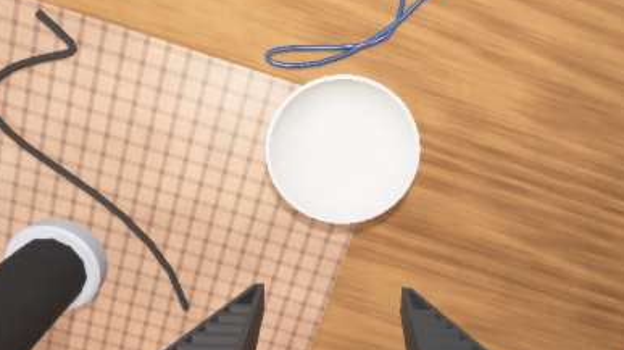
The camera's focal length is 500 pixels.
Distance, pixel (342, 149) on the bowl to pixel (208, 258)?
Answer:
Between pixel (342, 149) on the bowl and pixel (208, 258), the distance is 16.9 centimeters.
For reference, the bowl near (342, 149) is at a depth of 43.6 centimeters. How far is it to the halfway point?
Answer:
That would be 21.8 centimeters.
